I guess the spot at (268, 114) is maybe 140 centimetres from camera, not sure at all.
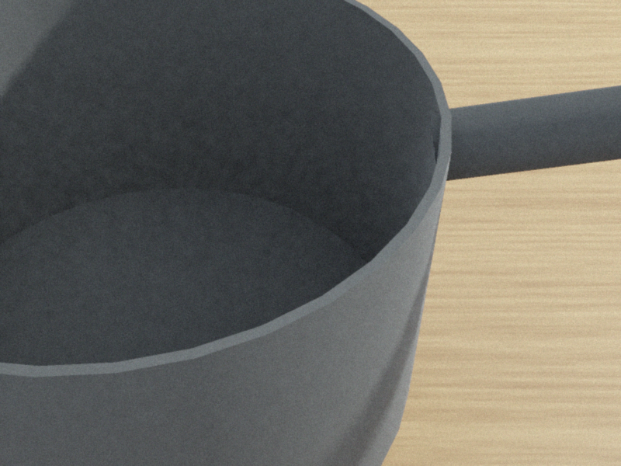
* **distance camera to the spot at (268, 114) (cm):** 37.3
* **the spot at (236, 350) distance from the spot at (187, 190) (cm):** 21.6
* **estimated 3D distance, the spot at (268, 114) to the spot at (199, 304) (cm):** 8.4
